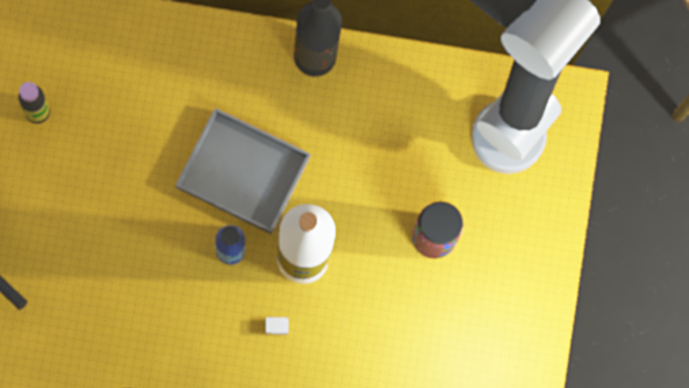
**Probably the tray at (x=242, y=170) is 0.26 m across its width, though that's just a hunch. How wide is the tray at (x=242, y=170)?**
About 0.19 m.

